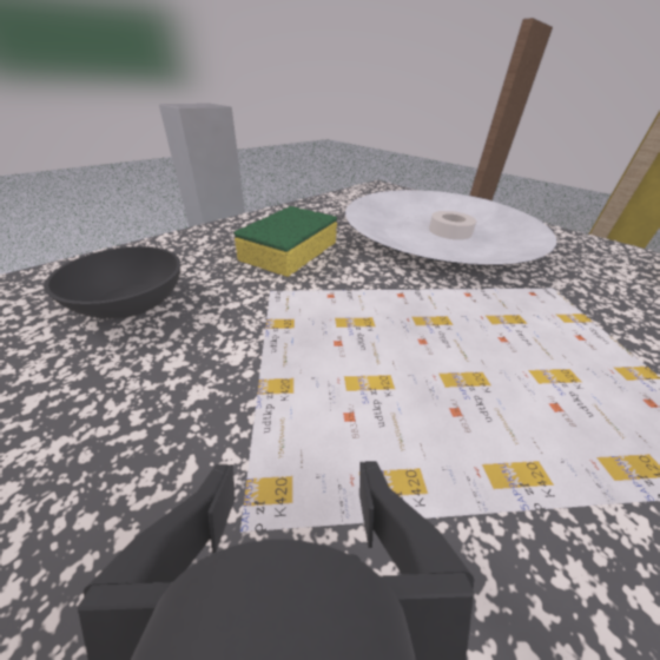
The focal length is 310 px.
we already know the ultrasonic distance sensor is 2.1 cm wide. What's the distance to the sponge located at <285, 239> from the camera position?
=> 32.2 cm.
